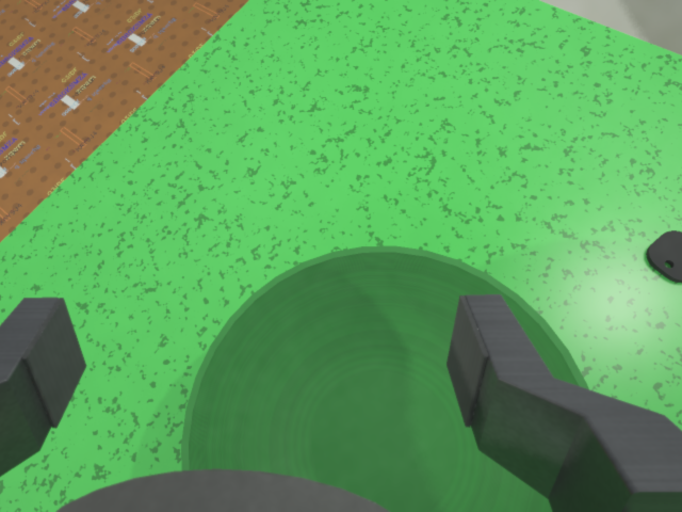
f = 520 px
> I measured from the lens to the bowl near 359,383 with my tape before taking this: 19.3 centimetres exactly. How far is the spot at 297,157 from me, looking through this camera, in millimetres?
That's 239 mm.
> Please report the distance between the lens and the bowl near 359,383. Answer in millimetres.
Depth: 193 mm.
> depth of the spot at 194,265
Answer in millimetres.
That's 221 mm.
